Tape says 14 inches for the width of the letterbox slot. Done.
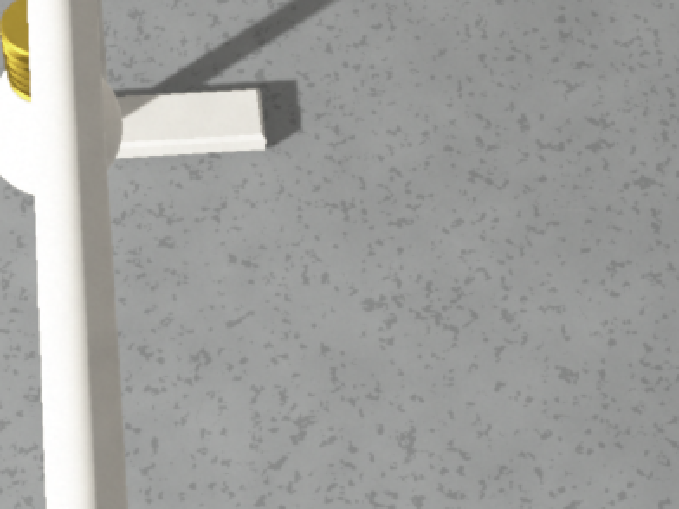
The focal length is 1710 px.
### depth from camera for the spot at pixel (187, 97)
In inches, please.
About 32.5 inches

